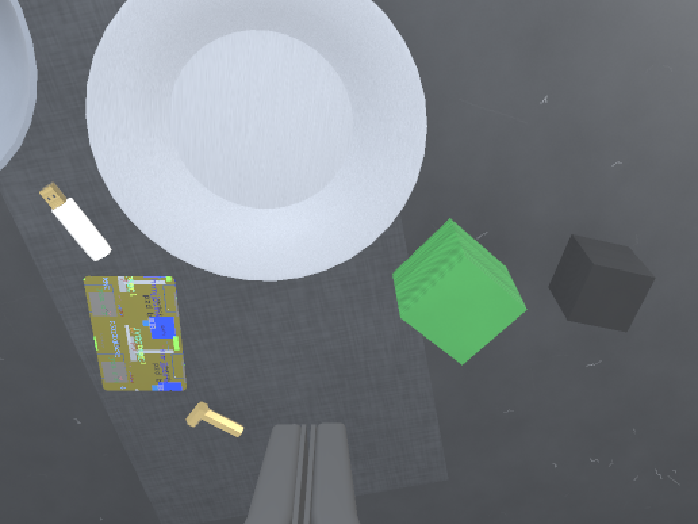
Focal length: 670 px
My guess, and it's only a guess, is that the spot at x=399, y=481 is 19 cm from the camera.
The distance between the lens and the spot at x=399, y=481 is 49.1 cm.
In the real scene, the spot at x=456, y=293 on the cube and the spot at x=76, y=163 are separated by 21.9 cm, point to point.
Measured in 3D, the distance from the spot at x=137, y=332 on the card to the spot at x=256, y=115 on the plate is 16.1 cm.
